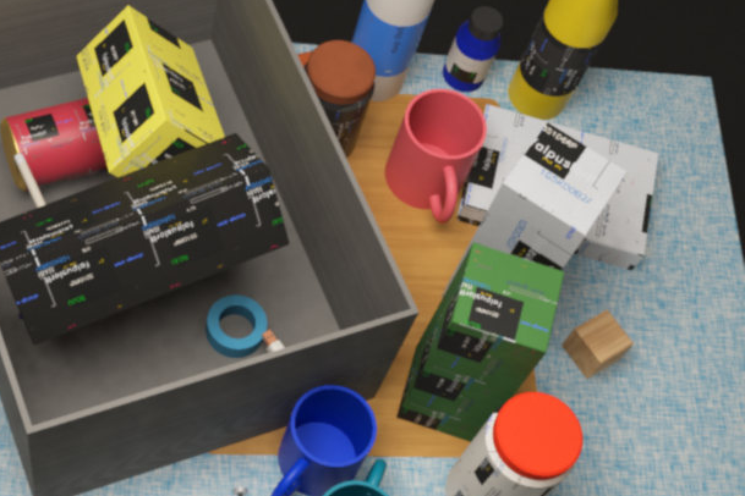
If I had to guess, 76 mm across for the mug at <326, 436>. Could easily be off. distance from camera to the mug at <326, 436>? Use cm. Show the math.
Physical span ≈ 6.7 cm
Endpoints: (282, 437), (360, 467)
Span in the image = √((360 - 282)² + (467 - 437)²) = 84 px
Focal length ≈ 1300 px
Distance from the camera = focal length · physical span / span in the image = 1300 · 6.7 / 84 = 103.7 cm
